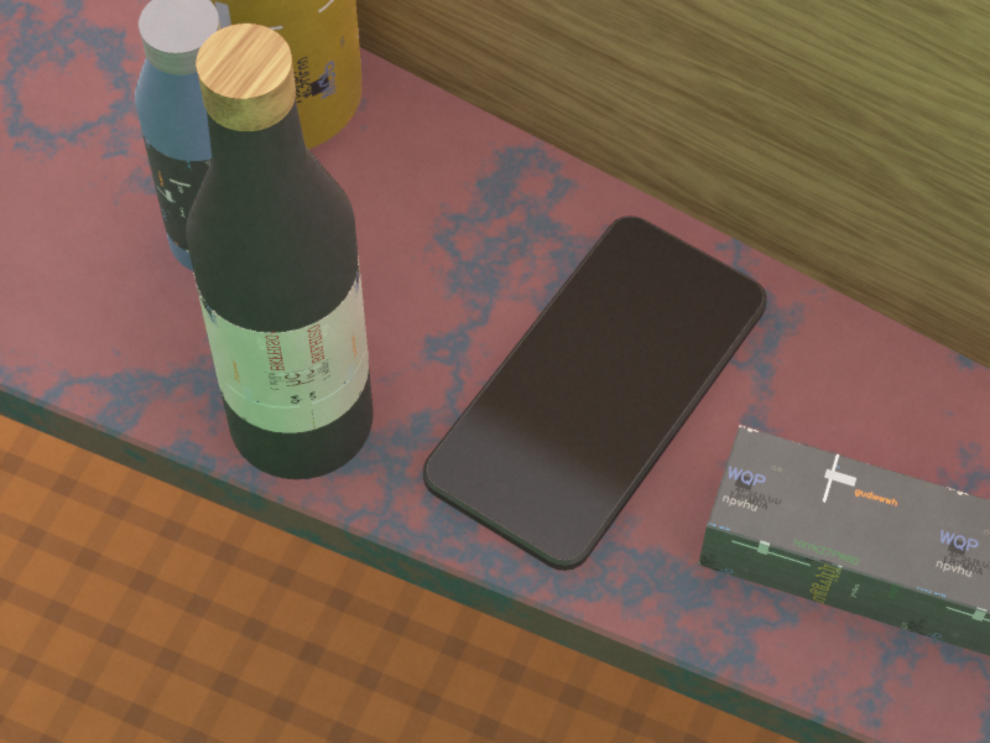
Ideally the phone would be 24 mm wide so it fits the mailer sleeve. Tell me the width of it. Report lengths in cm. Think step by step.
Depth ~ 84.0 cm
Edges: (522, 336), (670, 442)
Span in pixels = sqrt((670 - 522)**2 + (442 - 336)**2) = 182 px
Focal length ~ 2040 px
True span = depth * span in pixels / focal length = 84.0 * 182 / 2040 = 7.5 cm
